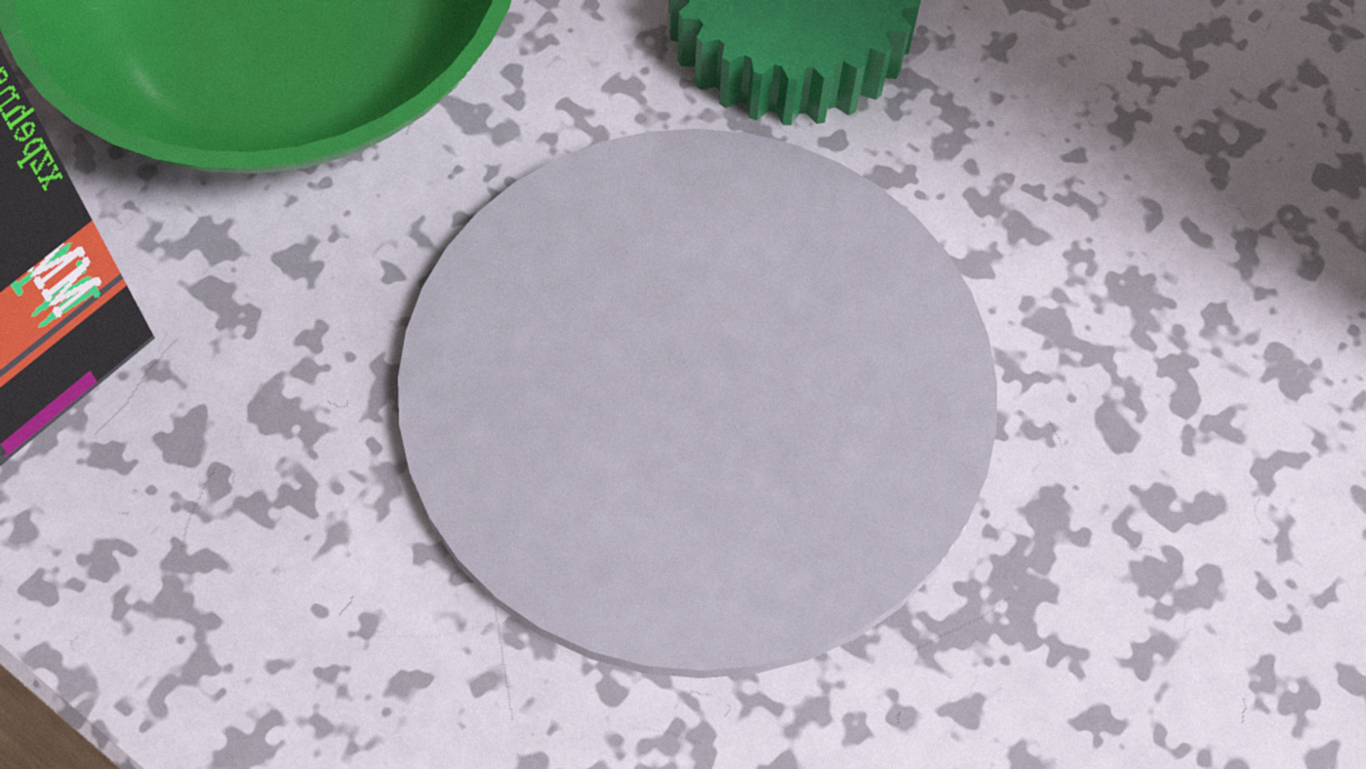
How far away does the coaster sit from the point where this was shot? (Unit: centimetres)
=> 27 centimetres.
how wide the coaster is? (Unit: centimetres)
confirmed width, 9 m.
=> That 9 m doesn't fit this picture. I'd estimate 9 centimetres.
